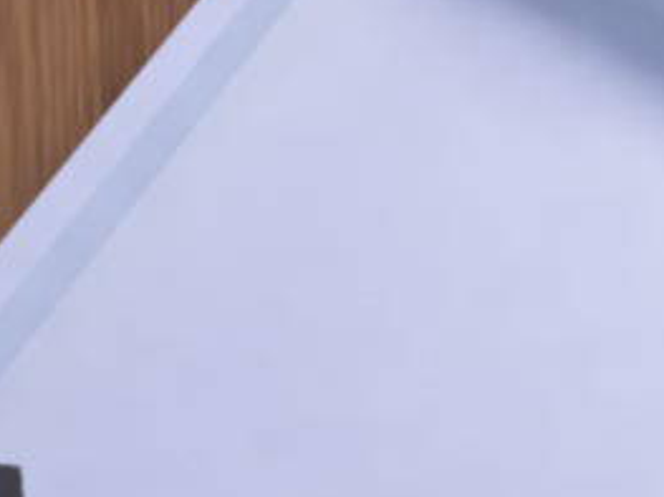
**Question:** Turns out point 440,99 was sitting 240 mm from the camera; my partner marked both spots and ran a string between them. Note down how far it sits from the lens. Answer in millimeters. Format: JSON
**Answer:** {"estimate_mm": 240}

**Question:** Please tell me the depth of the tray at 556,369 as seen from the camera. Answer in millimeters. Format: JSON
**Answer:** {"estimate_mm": 222}

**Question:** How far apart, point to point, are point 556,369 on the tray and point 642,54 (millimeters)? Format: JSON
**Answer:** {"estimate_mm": 68}

